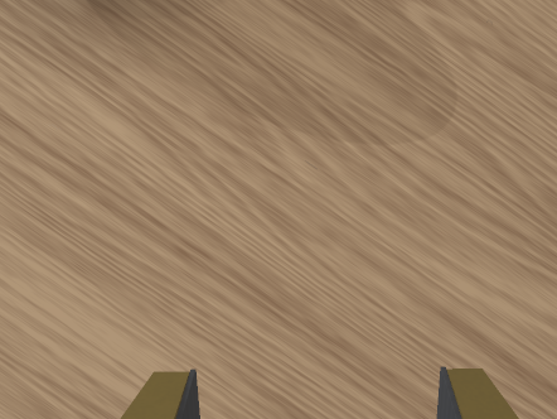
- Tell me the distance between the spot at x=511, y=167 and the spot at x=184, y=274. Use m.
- 0.138 meters
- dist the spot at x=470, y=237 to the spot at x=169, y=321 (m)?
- 0.124 meters
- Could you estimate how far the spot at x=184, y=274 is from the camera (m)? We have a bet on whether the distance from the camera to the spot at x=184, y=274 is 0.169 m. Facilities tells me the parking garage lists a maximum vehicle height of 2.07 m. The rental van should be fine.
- 0.247 meters
